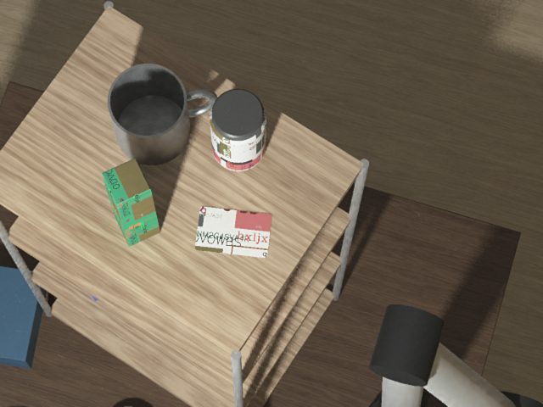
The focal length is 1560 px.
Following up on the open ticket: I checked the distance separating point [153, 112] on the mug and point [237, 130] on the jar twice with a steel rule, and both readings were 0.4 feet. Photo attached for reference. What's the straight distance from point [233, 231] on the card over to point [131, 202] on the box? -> 0.5 feet.
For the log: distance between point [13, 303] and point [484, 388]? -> 2 feet.
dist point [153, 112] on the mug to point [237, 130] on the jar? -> 0.4 feet.
